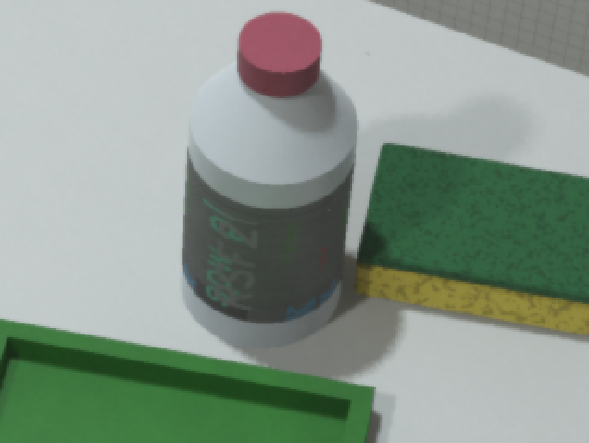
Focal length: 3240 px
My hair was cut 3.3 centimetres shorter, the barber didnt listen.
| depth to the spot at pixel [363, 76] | 132.8 centimetres |
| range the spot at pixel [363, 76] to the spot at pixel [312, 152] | 17.2 centimetres |
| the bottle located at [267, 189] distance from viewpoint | 116.4 centimetres |
